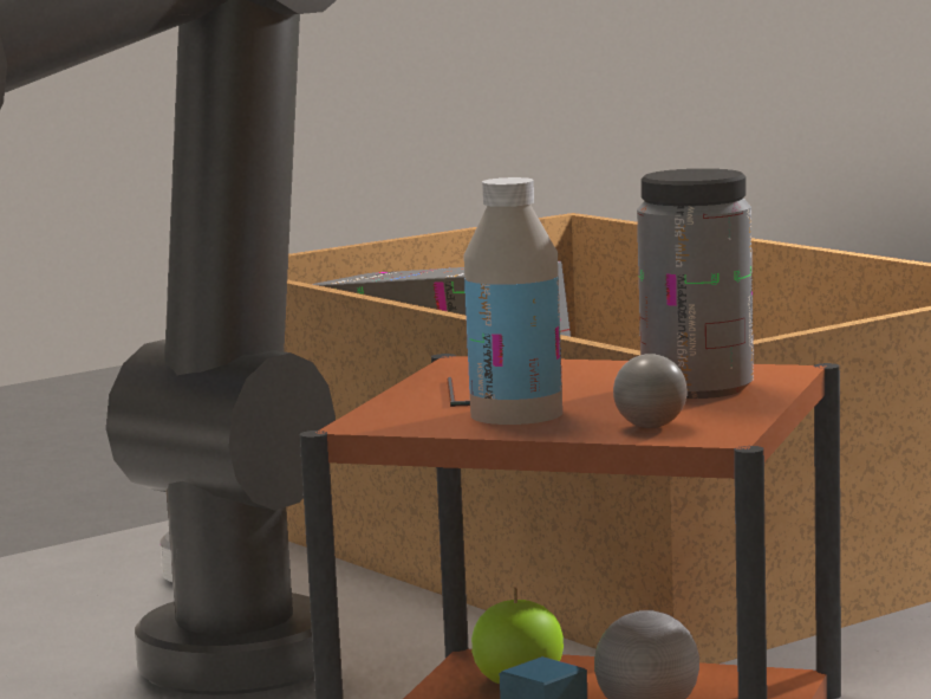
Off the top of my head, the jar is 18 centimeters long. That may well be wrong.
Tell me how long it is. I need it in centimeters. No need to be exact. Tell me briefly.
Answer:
The longest visible dimension of the jar is 14 centimeters.
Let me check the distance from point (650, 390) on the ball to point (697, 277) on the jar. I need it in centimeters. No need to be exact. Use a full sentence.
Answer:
Measured point to point, point (650, 390) on the ball and point (697, 277) on the jar are 11 centimeters apart.
